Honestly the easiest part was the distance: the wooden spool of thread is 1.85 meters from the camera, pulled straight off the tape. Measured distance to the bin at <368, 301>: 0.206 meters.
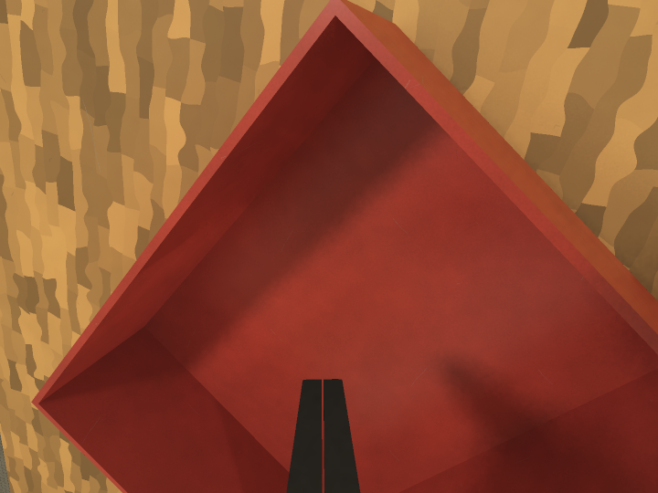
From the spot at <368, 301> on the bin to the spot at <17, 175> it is 0.213 meters.
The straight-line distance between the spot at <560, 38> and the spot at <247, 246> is 0.152 meters.
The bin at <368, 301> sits 0.206 meters from the camera.
